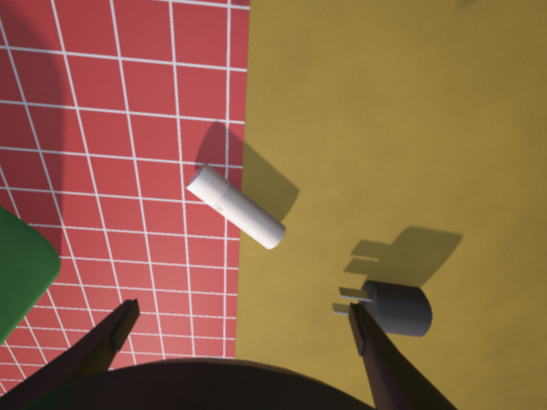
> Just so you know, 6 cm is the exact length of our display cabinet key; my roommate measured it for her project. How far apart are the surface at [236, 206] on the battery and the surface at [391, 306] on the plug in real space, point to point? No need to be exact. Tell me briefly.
Straight line: 10 cm.
